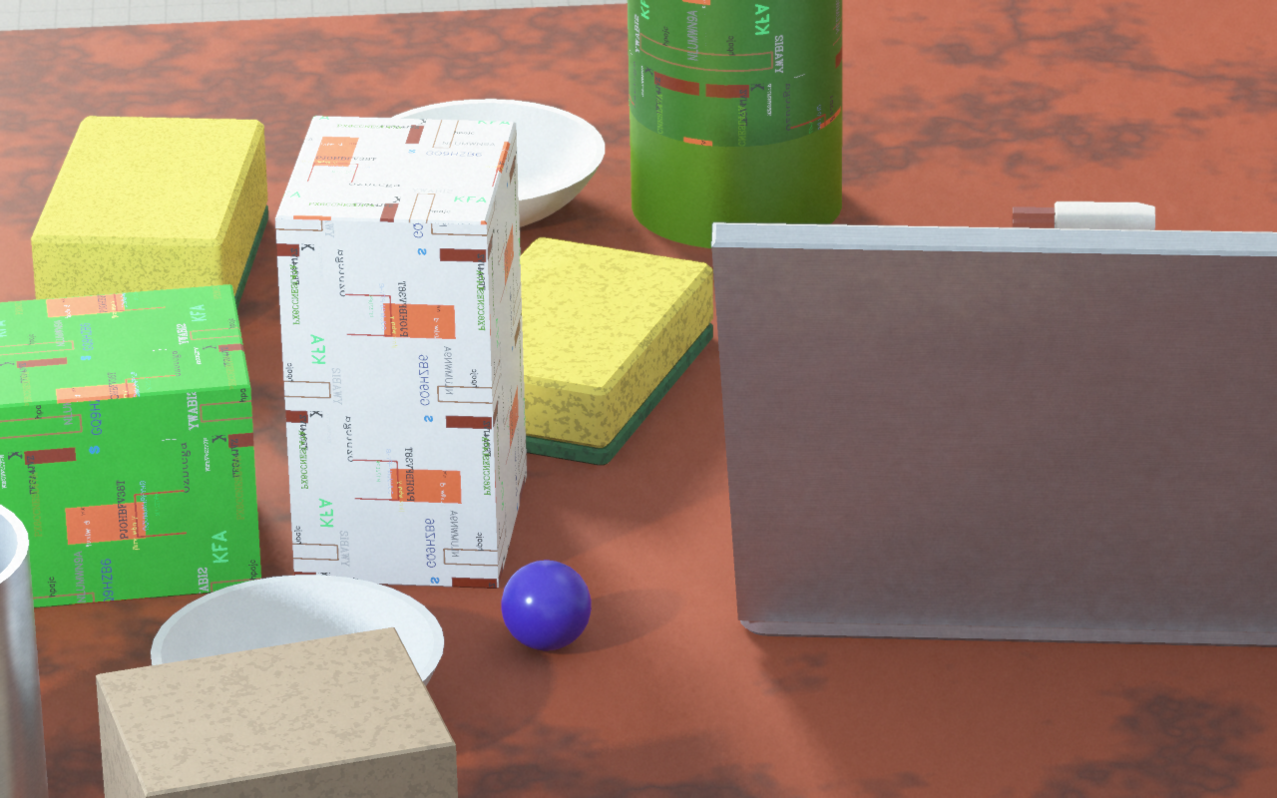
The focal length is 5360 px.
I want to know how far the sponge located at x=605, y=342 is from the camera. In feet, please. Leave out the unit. 5.8
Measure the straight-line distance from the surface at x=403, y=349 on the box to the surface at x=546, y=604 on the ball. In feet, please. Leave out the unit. 0.3
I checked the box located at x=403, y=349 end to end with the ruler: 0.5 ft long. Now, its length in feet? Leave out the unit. 0.5
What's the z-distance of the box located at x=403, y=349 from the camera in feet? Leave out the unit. 5.6
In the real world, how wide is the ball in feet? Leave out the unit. 0.1
